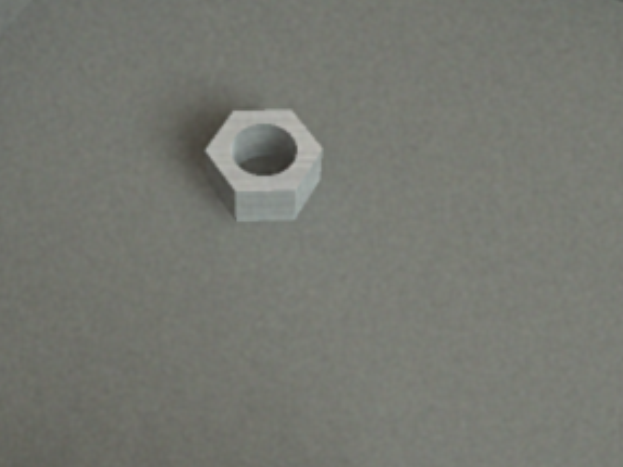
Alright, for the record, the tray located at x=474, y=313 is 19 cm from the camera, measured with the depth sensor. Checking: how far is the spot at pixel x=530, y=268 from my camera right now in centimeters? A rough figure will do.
about 20 cm
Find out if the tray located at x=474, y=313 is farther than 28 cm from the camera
no
